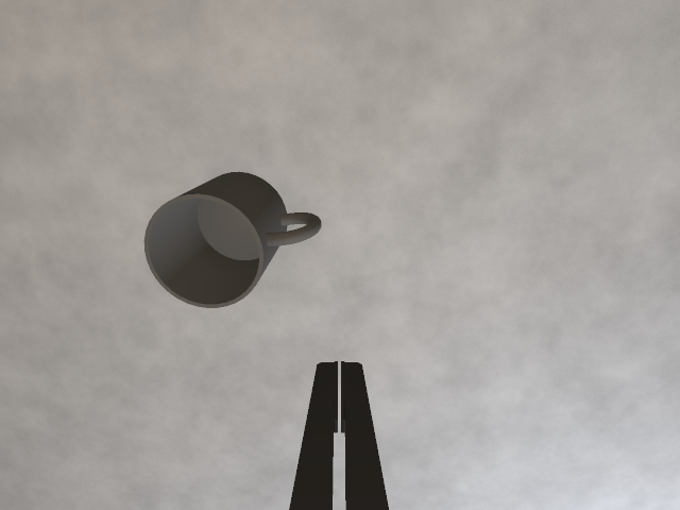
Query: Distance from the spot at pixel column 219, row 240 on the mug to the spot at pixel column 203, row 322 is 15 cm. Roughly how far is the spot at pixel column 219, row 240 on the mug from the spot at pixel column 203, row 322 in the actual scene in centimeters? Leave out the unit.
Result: 15
